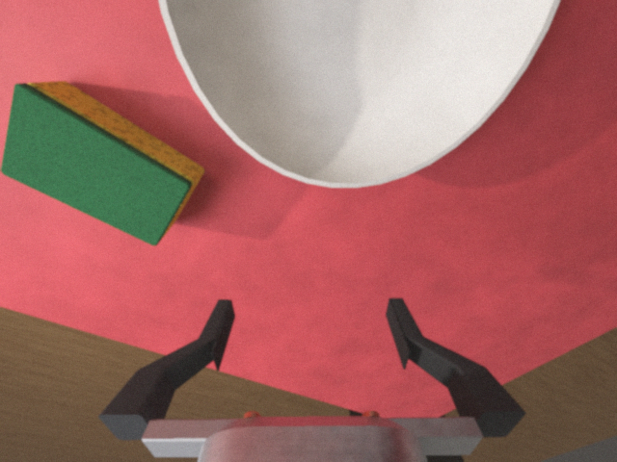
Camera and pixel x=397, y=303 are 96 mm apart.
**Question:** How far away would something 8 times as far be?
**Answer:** 768 mm

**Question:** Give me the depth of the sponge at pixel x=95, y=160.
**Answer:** 113 mm

